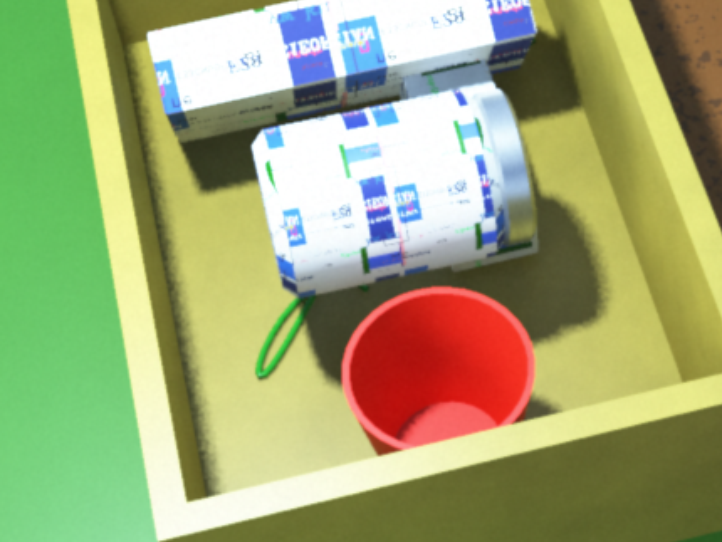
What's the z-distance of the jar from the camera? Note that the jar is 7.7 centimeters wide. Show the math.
Real size = 7.7 cm (your figure)
Endpoints: (379, 107), (415, 272)
Size in the image = √((415 − 379)² + (272 − 107)²) = 169 px
Focal length ≈ 1930 px
Distance = focal length × real size / size in the image = 1930 × 7.7 / 169 = 87.9 cm
